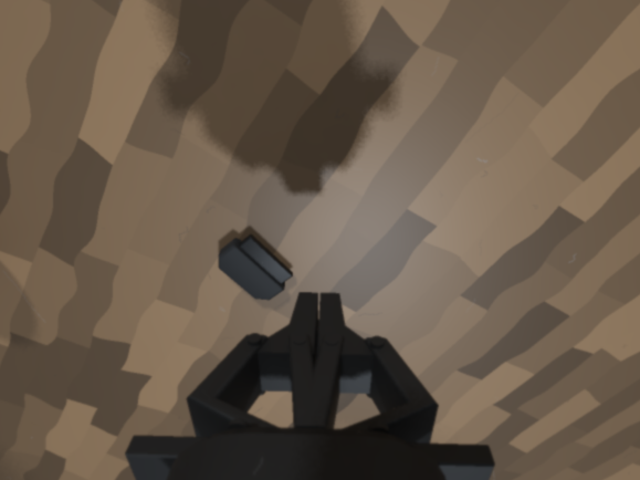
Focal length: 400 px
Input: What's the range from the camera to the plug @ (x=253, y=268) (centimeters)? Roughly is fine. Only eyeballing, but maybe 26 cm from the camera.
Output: 21 cm, roughly.
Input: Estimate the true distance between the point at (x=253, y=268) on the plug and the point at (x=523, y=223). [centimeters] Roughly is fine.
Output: I'd say 15 cm.
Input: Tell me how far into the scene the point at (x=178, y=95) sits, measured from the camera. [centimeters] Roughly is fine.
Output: I'd say 18 cm.
